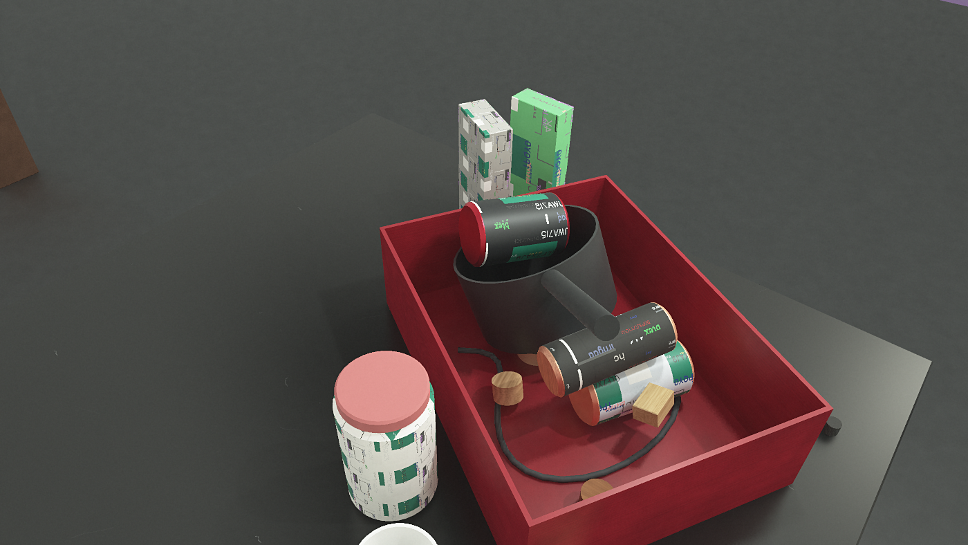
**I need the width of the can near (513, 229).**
Close to 2.8 inches.

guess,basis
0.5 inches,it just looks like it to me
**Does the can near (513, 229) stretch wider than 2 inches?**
yes

